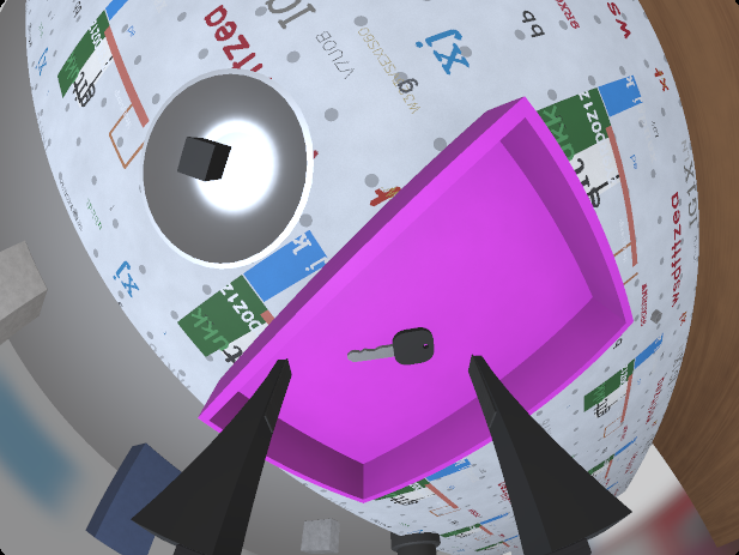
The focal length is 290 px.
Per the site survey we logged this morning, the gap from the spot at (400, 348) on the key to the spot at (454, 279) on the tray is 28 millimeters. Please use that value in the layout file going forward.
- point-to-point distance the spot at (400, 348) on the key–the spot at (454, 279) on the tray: 28 millimeters
